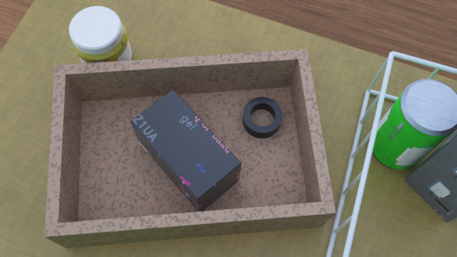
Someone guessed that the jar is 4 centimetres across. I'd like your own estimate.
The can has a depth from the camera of 49 centimetres.
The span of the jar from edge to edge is 6 centimetres.
